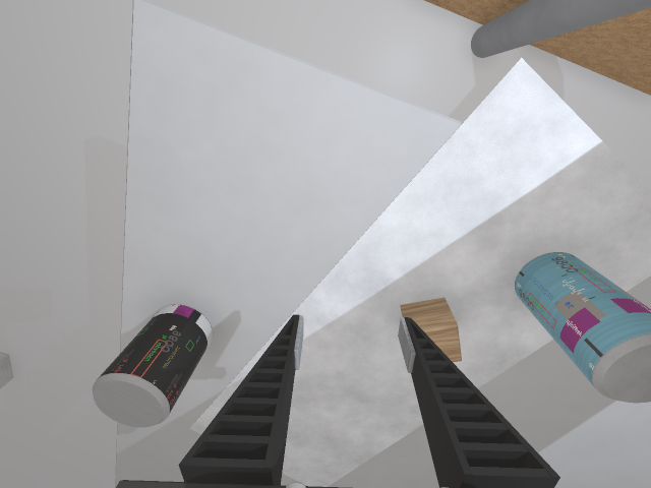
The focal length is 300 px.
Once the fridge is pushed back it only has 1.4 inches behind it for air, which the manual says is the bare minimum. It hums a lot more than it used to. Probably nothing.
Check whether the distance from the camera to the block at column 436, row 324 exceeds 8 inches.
yes
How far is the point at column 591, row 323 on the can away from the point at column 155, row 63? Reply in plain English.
It's about 15.9 inches.
